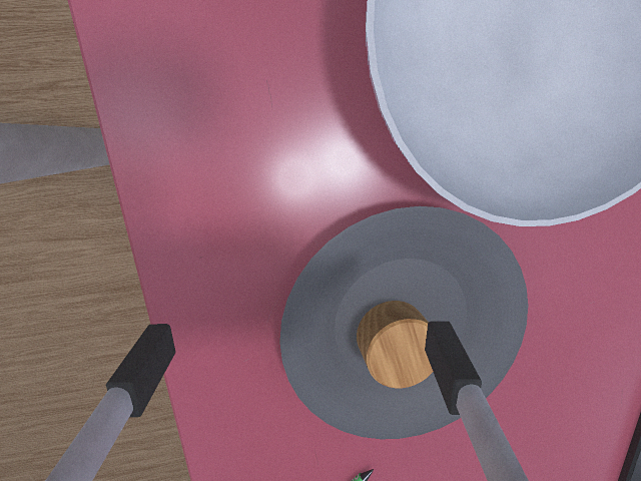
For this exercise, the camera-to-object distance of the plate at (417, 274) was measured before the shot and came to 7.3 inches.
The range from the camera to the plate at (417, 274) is 7.3 inches.
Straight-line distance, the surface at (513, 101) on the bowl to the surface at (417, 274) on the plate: 3.6 inches.
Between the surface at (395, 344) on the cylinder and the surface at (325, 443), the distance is 3.4 inches.
